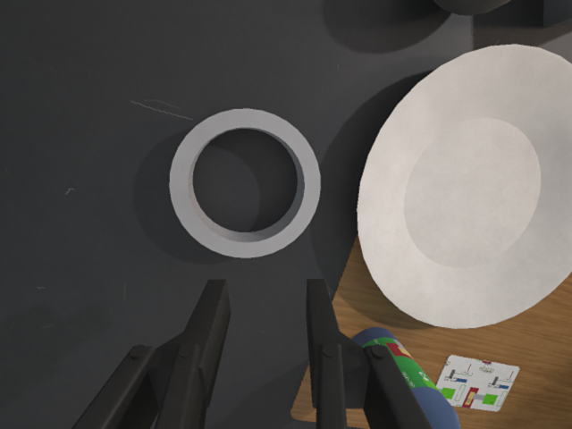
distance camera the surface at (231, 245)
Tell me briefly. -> Depth: 209 mm.
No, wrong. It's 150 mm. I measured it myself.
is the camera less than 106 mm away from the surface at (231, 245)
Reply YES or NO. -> NO.
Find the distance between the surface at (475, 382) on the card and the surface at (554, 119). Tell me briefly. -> 179 mm
